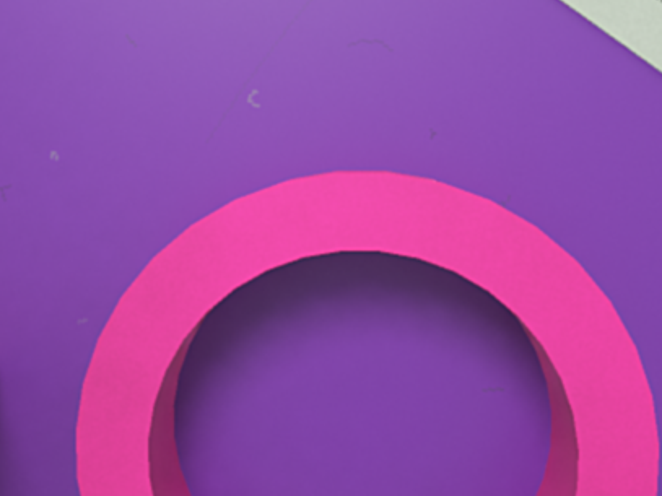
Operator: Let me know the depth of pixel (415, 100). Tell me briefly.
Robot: Maybe 187 millimeters.
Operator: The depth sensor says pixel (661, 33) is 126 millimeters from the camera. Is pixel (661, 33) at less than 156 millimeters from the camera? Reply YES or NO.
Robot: YES
